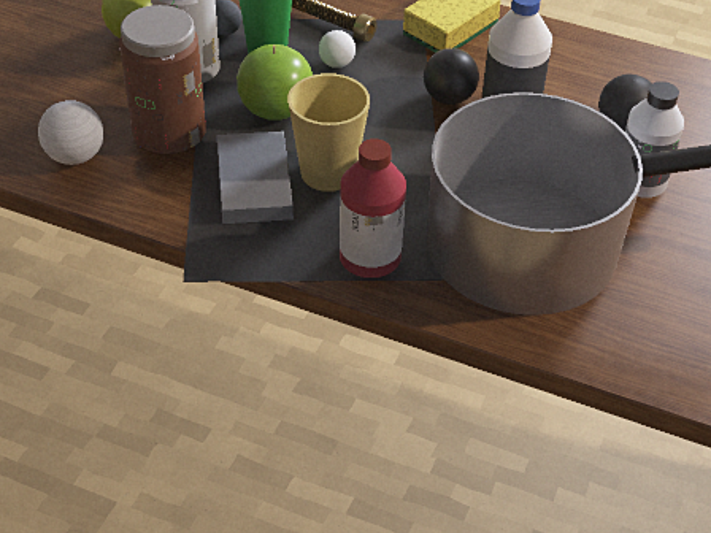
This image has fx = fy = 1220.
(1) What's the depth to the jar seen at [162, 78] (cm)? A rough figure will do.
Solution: 124 cm
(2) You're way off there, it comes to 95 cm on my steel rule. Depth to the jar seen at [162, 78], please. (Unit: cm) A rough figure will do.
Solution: 95 cm
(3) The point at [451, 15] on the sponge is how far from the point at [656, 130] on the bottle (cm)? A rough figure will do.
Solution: 26 cm
